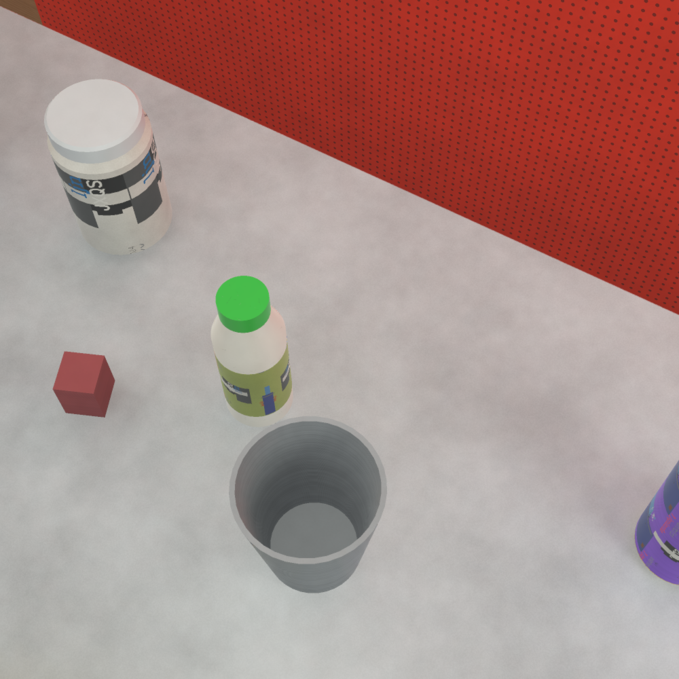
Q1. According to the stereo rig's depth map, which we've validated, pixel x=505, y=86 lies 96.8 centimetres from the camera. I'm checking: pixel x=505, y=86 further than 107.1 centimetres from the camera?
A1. No

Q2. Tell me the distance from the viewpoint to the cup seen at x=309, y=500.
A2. 62 centimetres

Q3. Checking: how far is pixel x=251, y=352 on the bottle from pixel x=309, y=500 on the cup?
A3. 10.6 centimetres

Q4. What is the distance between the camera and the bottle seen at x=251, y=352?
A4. 57.7 centimetres

